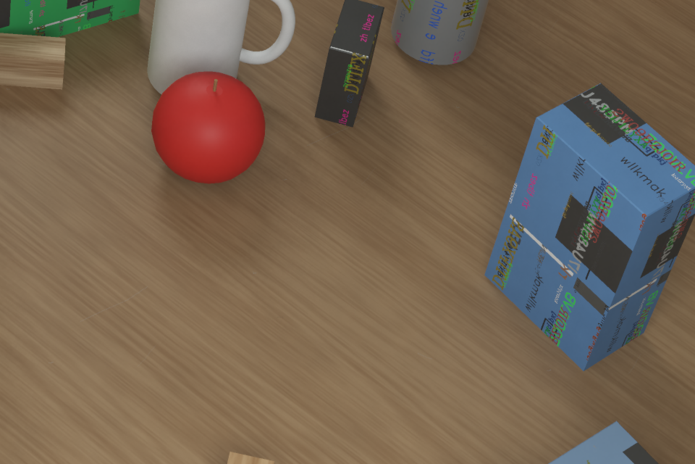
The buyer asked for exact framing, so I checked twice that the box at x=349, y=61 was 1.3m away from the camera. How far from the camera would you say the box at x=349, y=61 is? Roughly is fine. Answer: The camera sees the box at x=349, y=61 at a depth of 1.3m.
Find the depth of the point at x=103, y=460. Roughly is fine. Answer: The scene depth at the point at x=103, y=460 is 1.1m.
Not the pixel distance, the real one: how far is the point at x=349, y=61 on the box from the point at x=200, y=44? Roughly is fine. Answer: A string stretched from the point at x=349, y=61 on the box to the point at x=200, y=44 would measure 0.1m.
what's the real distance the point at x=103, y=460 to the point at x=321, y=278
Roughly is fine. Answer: Straight-line distance, the point at x=103, y=460 to the point at x=321, y=278: 0.2m.
